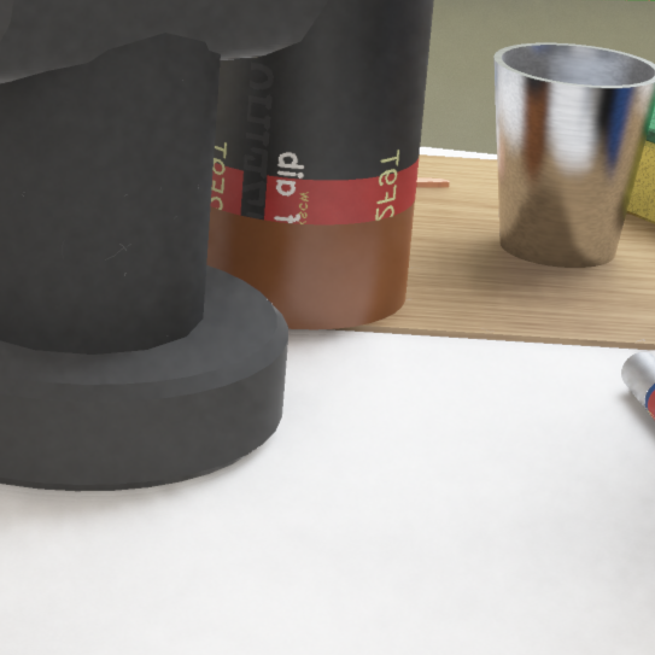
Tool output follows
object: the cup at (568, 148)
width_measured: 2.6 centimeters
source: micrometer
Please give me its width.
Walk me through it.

Physical size = 2.6 cm (from the question)
Answer: 2.6 cm
